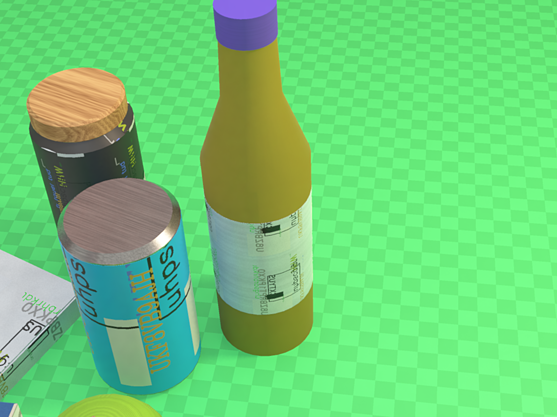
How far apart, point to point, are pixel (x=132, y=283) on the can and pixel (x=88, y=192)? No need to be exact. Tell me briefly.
0.06 meters or so.

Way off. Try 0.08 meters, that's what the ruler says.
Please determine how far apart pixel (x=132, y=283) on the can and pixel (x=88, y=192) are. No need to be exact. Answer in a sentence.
I get 0.08 meters.

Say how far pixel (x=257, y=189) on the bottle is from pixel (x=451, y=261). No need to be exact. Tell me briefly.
Straight line: 0.27 meters.

